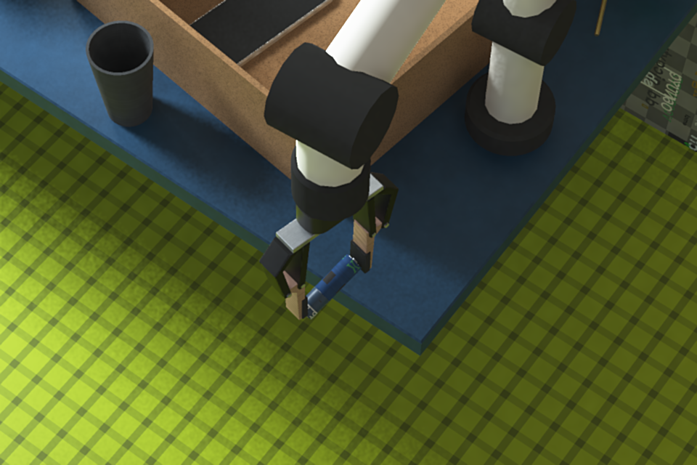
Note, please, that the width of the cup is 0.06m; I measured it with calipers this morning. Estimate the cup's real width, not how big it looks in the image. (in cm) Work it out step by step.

Real span ~ 6.0 cm (given)
There's nothing to calculate: the width is 6.0 cm.
